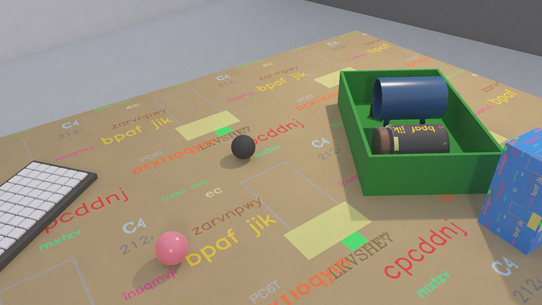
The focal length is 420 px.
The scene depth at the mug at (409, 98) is 71.4 cm.
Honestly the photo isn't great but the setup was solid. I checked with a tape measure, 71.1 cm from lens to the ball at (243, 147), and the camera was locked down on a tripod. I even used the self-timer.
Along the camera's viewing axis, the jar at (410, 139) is 65.7 cm out.
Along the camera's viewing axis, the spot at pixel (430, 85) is 71.8 cm out.
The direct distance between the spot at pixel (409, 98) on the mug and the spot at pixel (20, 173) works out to 66.3 cm.
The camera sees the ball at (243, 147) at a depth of 71.1 cm.
